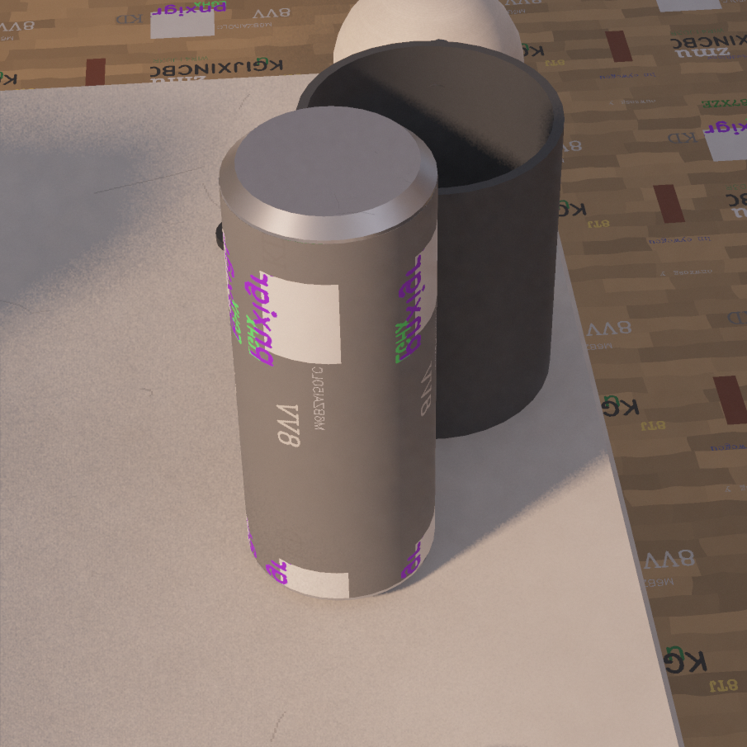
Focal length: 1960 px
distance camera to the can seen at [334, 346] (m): 0.476
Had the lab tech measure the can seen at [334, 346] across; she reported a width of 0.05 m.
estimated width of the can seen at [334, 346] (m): 0.05
